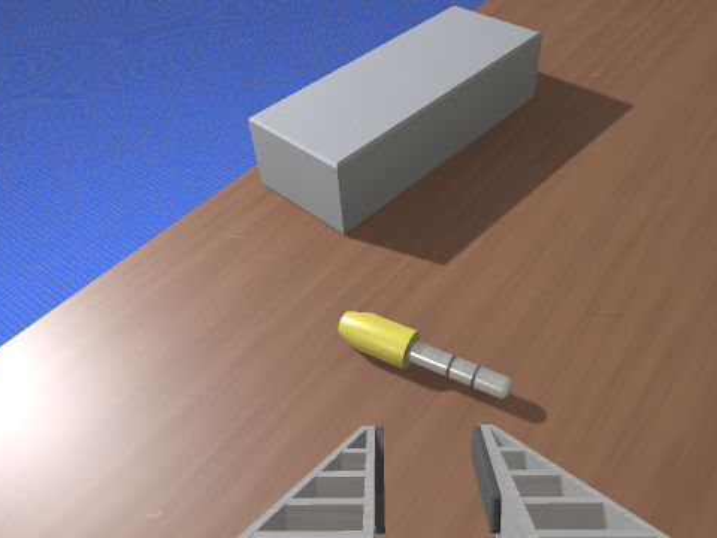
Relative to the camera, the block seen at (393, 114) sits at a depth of 23.2cm.
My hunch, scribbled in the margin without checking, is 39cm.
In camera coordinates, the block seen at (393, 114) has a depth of 23.2cm.
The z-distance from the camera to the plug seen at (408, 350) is 18.7cm.
